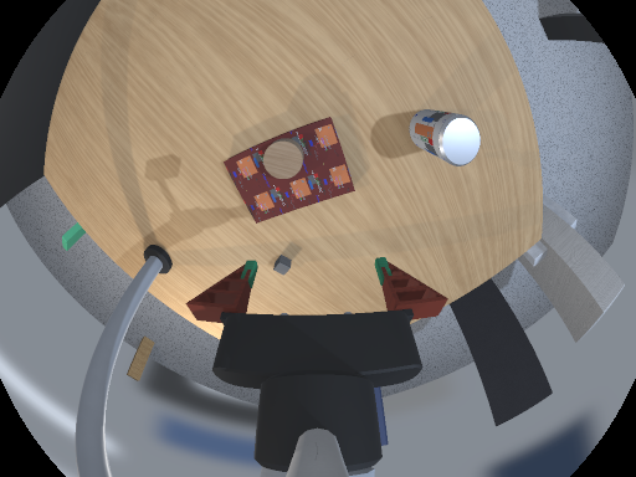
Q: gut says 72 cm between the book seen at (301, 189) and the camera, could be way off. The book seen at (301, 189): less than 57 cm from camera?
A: Yes
